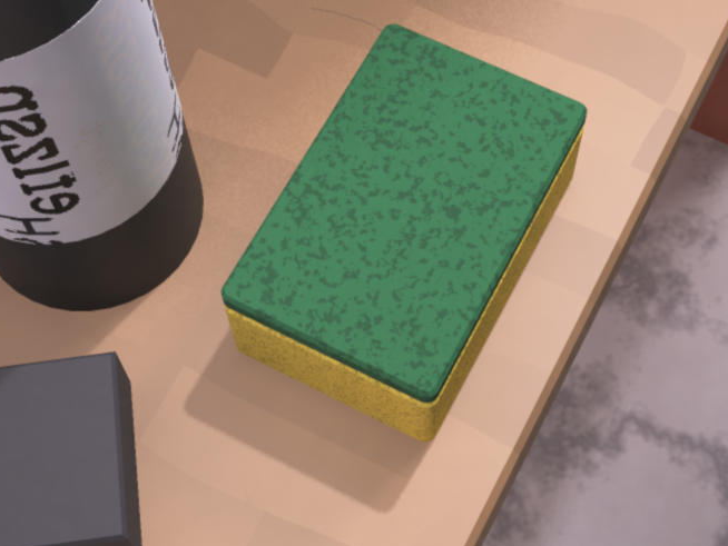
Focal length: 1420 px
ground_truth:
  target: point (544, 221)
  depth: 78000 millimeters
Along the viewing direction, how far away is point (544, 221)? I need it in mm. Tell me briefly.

It looks closer to 366 millimeters, so I'd double-check that 78000 millimeters.

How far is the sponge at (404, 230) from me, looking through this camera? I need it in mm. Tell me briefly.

It's about 338 millimeters away.

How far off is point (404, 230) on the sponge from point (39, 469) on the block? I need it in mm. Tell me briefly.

101 millimeters

